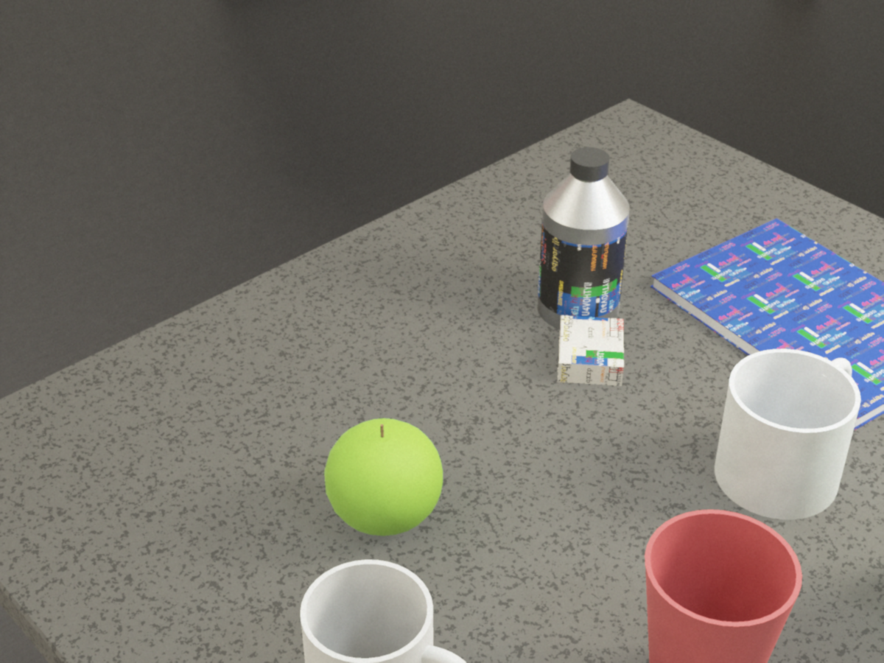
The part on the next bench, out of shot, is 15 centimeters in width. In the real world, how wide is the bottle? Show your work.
Distance from the camera ≈ 105.9 cm
Edges: (541, 235), (625, 241)
Apparent size = sqrt((625 - 541)^2 + (241 - 235)^2) = 84 px
Focal length ≈ 1340 px
Real size = distance from the camera * apparent size / focal length = 105.9 * 84 / 1340 = 6.6 cm
